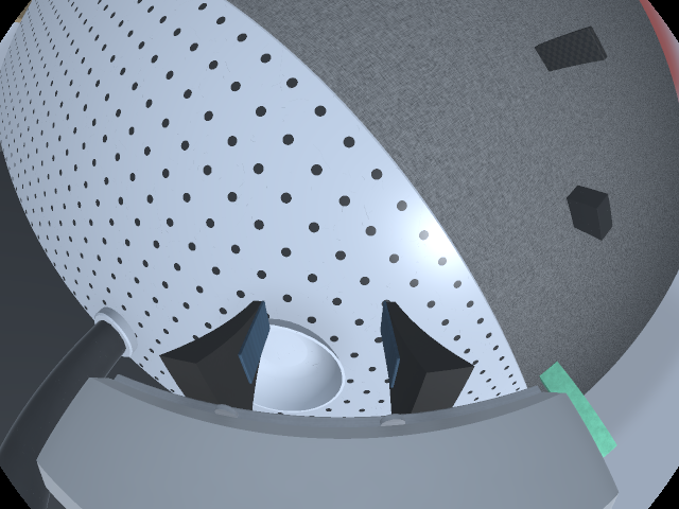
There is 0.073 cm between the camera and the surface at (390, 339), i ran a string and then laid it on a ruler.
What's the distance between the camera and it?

Roughly 0.073 metres. The 0.073 cm figure must have the wrong number or unit.

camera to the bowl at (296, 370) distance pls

The depth is 0.29 metres.

